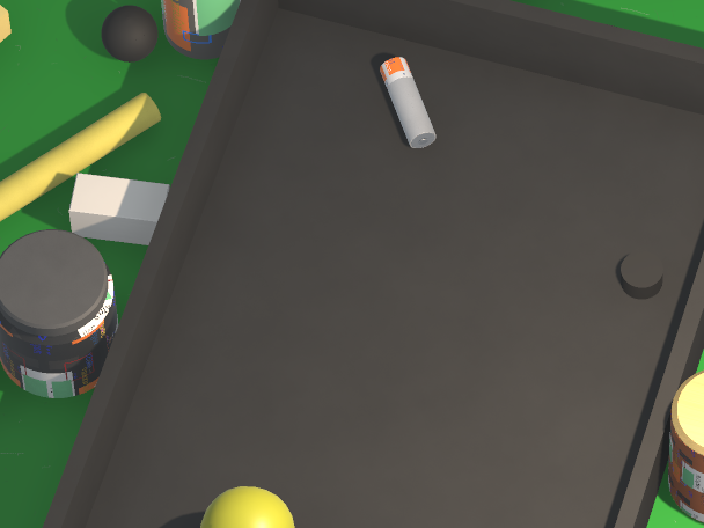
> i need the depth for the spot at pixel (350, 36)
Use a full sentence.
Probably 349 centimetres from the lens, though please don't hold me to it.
The distance from the camera to the spot at pixel (350, 36) is 435 centimetres.
